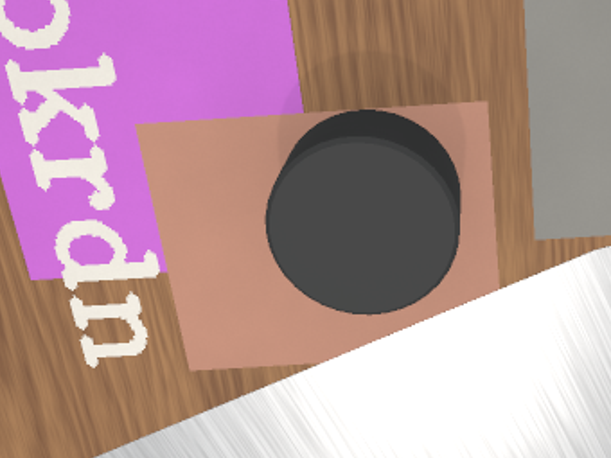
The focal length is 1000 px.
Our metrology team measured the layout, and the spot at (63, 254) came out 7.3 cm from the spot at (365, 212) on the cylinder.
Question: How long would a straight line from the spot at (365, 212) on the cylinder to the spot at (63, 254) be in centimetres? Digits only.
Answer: 7.3

